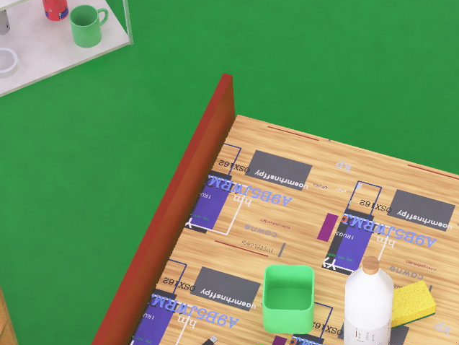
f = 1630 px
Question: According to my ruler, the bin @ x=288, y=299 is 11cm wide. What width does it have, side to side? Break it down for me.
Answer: True size ≈ 11.0 cm (as stated)
There's nothing to calculate: the width is 11.0 cm.
